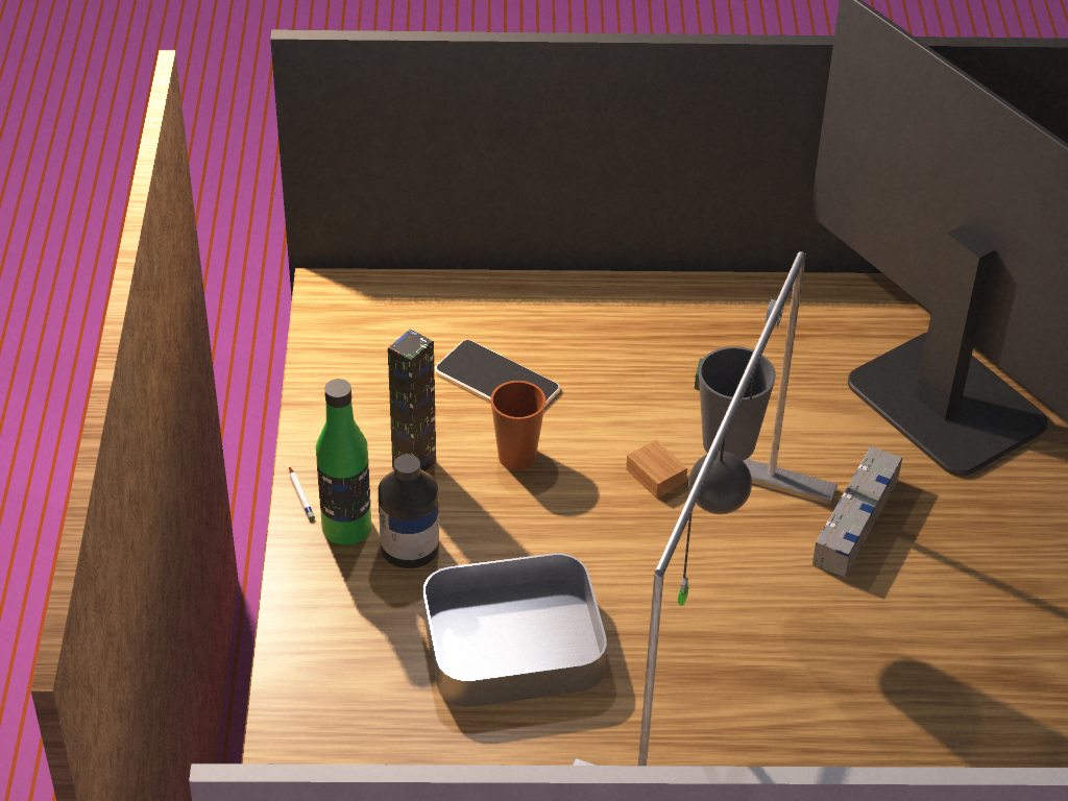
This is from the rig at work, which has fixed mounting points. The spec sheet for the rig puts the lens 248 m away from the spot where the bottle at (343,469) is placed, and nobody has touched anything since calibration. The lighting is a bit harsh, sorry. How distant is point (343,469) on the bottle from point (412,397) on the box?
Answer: It comes to 13cm.
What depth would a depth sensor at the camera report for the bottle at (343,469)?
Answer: I think there's been a mix-up: it looks like 248cm, not 248 m.
